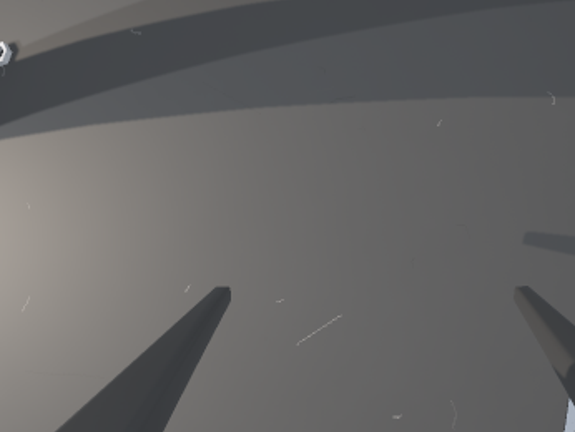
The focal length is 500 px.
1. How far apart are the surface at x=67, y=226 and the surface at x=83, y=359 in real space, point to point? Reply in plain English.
Around 3 inches, point to point.
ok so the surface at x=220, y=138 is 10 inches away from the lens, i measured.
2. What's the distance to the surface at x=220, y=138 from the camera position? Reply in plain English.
Based on your figure, 10 inches.
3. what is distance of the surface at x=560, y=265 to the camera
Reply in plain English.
9 inches.
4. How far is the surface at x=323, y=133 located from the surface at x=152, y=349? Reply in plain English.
Straight line: 7 inches.
